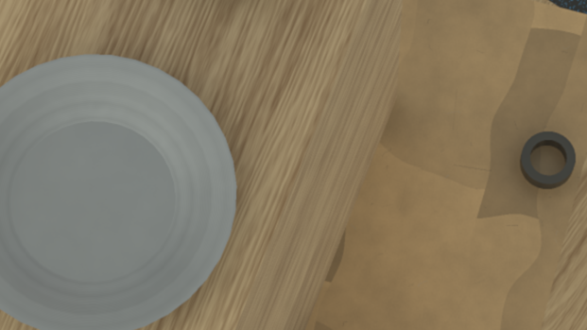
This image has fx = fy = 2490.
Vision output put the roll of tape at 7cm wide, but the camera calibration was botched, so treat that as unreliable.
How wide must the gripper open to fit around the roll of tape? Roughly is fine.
roughly 5cm
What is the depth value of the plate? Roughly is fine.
roughly 167cm
